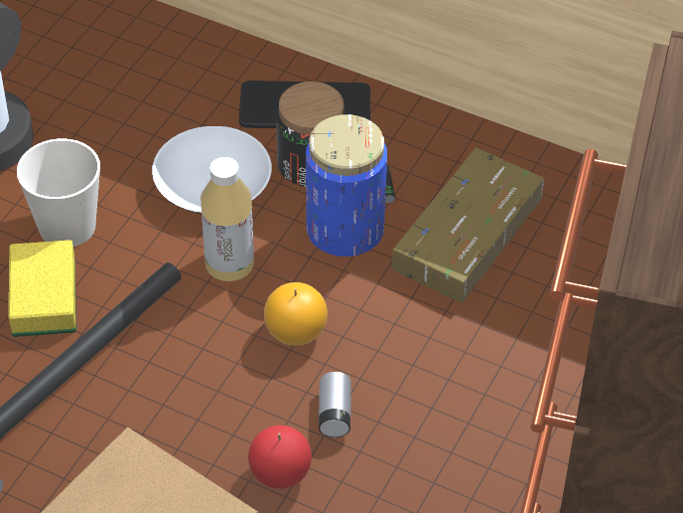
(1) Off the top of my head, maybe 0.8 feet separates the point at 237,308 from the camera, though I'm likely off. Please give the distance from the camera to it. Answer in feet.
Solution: 6.8 feet.
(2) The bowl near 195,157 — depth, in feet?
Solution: 7.2 feet.
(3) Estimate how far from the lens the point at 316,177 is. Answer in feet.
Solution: 6.7 feet.
